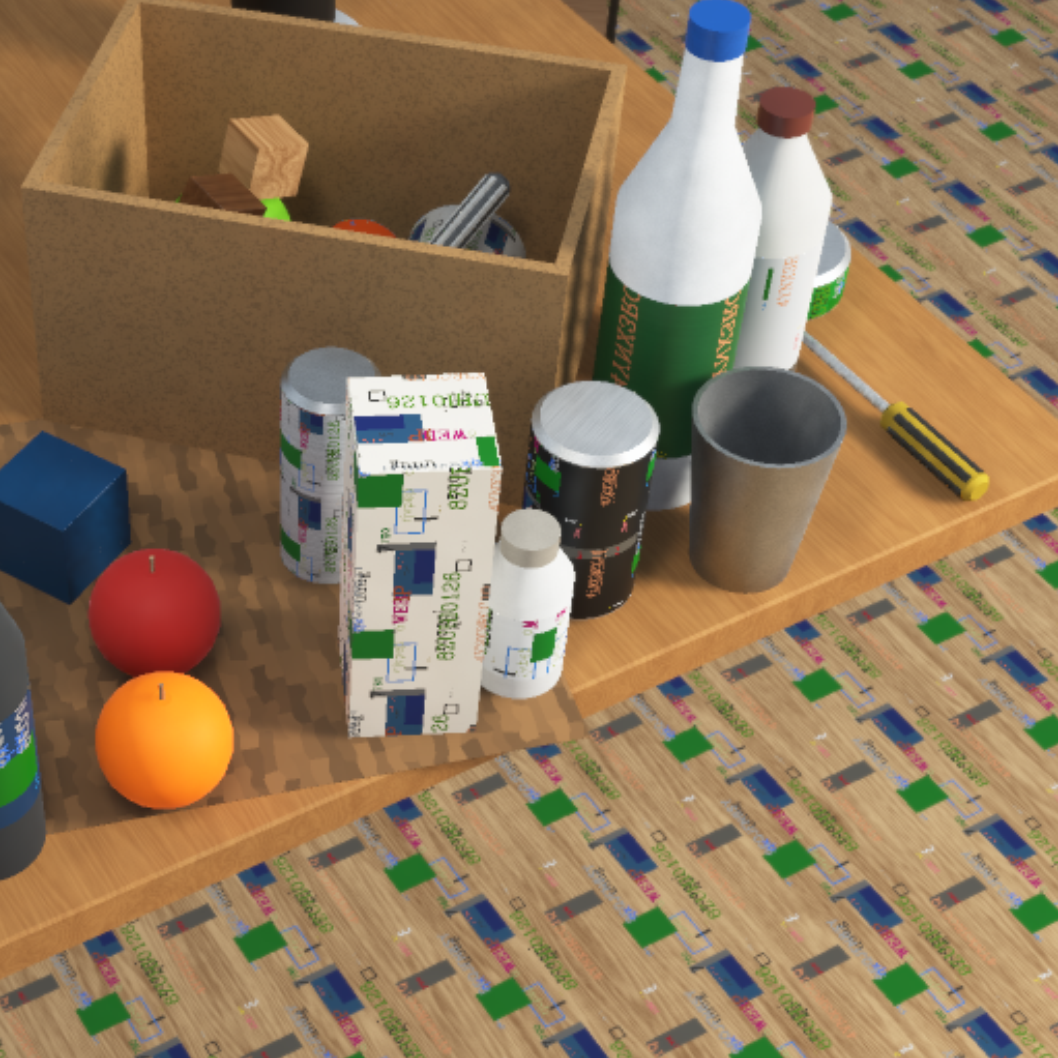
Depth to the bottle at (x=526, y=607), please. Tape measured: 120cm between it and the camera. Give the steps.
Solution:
Distance ≈ 120.0 cm (from the question)
So the depth is 120.0 cm.
